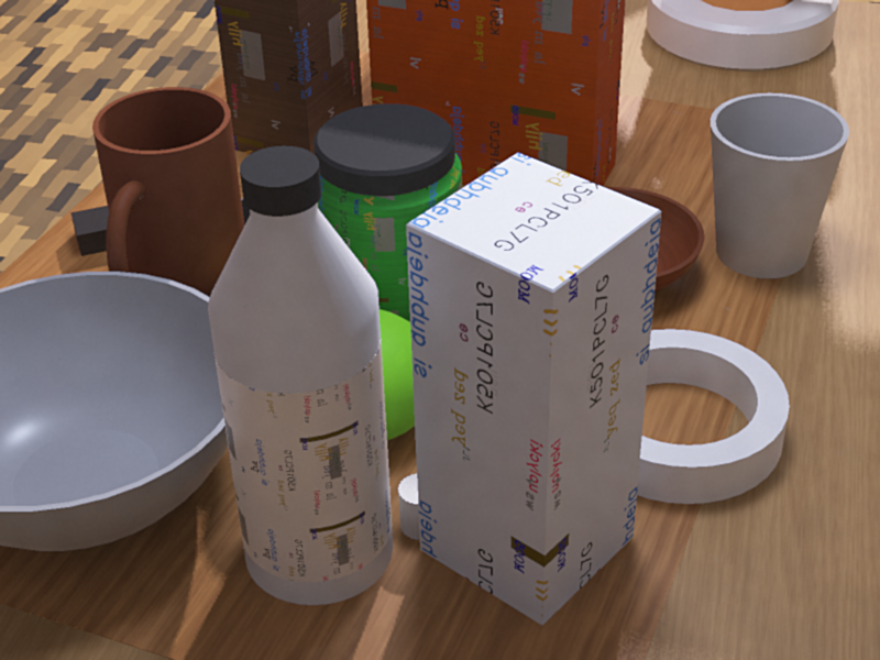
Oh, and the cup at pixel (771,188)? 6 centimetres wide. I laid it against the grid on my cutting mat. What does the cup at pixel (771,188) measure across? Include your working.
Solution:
Physical size: about 6.0 cm (from the question)
So the width is 6.0 cm.
